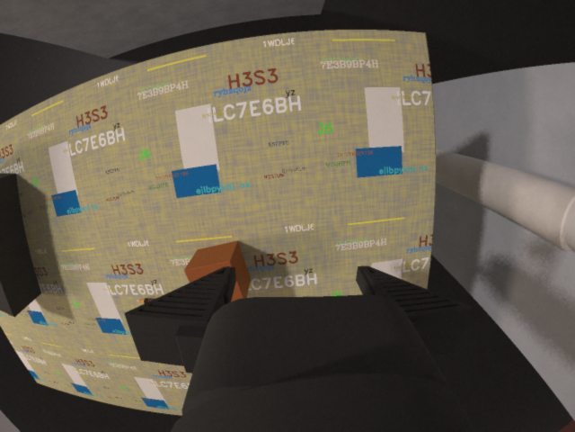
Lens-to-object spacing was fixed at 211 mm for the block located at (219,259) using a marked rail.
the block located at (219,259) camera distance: 211 mm
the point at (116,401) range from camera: 330 mm
